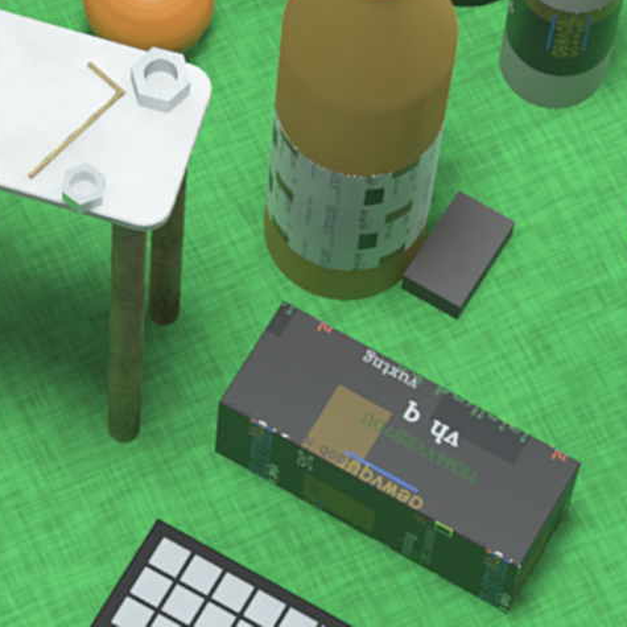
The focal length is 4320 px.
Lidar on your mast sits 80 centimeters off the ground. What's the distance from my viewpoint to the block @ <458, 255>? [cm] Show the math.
Physical size ~ 3.6 cm
Opposite edges: (429, 236), (486, 273)
Size in the image = sqrt((486 - 429)**2 + (273 - 236)**2) = 68 px
Distance = focal length * physical size / size in the image = 4320 * 3.6 / 68 = 228.7 cm
